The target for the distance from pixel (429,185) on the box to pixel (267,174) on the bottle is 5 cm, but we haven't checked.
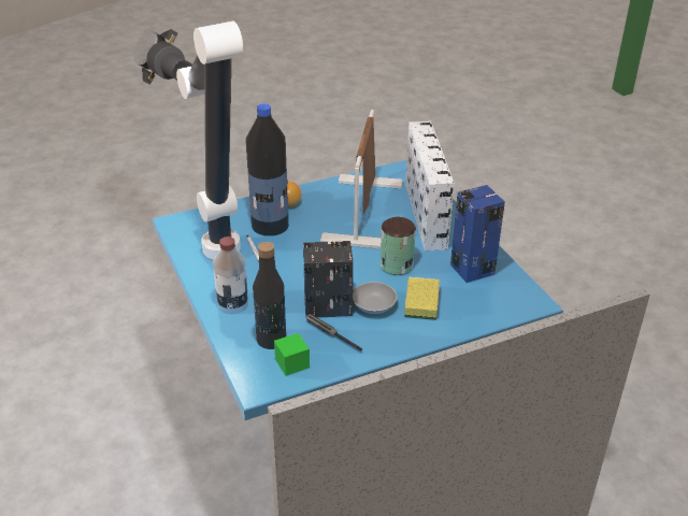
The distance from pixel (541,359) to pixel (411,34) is 325 cm.
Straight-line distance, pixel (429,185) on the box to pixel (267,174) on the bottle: 36 cm.
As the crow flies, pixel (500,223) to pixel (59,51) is 319 cm.
